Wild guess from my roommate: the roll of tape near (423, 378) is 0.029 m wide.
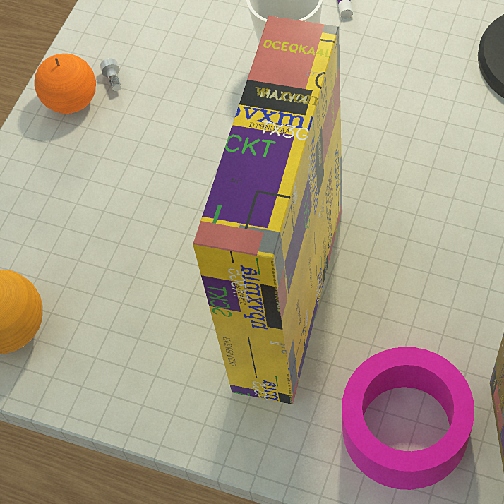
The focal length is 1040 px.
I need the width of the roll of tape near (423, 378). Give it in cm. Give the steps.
Depth ~ 85.6 cm
Opposite edges: (342, 418), (474, 418)
Apparent span = 474 - 342 = 132 px
Actual span = depth * apparent span / focal length = 85.6 * 132 / 1040 = 10.9 cm
